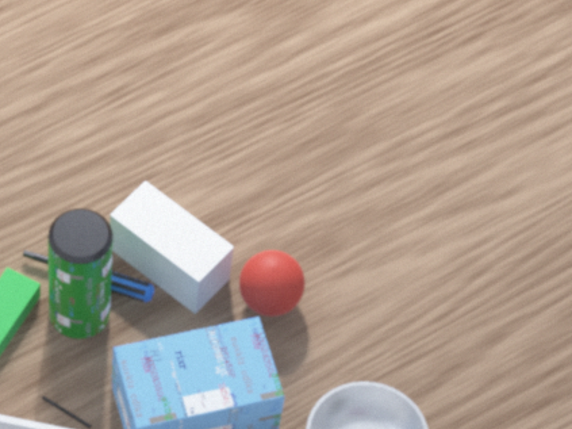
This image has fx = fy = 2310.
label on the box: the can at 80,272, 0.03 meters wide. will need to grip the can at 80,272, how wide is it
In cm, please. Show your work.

Real size: about 3.0 cm, as given
Answer: 3.0 cm
